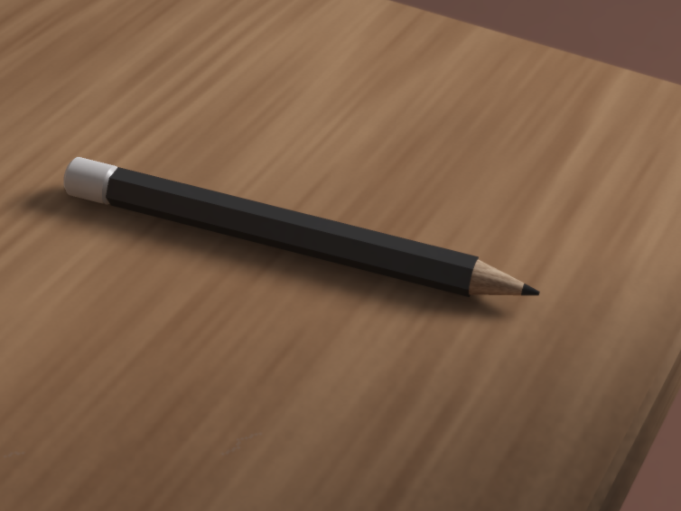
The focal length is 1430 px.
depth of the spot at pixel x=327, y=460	30 centimeters.
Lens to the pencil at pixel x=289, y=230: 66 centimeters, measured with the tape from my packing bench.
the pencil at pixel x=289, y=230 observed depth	66 centimeters.
